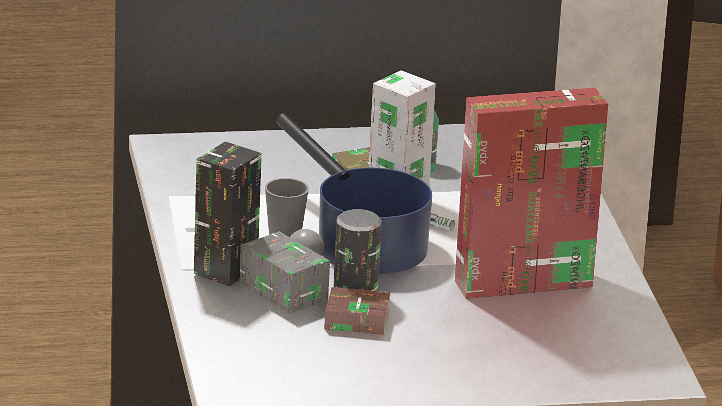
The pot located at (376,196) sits 5.15 m from the camera.
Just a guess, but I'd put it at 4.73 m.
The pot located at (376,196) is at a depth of 5.15 m.
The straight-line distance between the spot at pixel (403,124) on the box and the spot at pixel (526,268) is 0.32 m.
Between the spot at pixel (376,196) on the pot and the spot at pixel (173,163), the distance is 0.38 m.
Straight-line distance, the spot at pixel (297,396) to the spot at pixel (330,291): 0.32 m.
